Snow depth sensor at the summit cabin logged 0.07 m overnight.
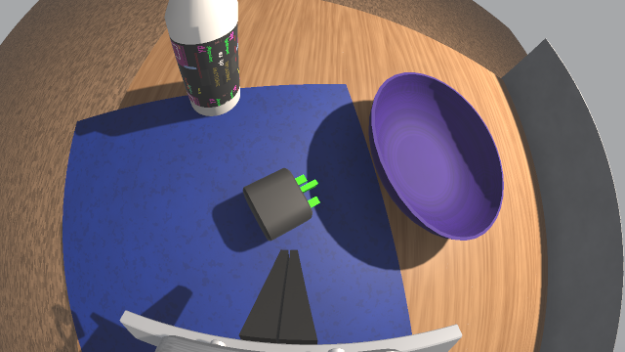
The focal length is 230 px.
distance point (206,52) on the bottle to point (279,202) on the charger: 0.12 m.
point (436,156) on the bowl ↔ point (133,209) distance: 0.33 m.
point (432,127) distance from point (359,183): 0.13 m.
